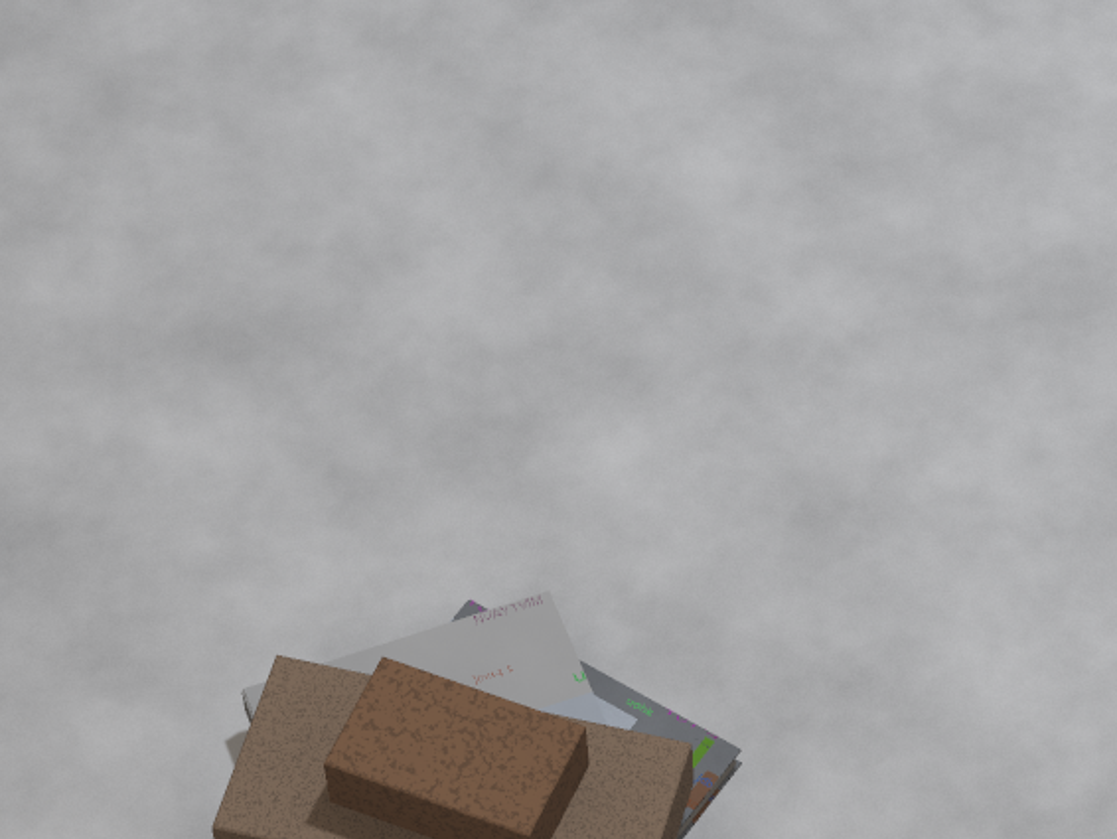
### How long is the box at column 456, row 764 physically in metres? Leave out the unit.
0.09

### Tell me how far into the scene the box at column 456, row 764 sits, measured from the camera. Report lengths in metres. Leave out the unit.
1.89

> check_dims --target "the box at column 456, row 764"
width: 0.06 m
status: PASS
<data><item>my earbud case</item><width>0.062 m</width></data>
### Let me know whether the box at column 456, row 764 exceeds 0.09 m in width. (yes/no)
No.

